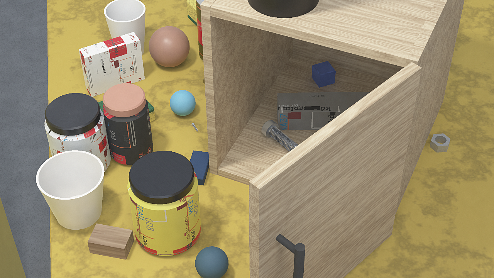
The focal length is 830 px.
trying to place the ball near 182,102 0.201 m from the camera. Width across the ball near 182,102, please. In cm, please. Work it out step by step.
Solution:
Distance from the camera ≈ 127.0 cm
Opposite edges: (170, 102), (195, 102)
Size in pixels = 195 - 170 = 25 px
True size = distance from the camera · size in pixels / focal length = 127.0 · 25 / 830 = 3.8 cm
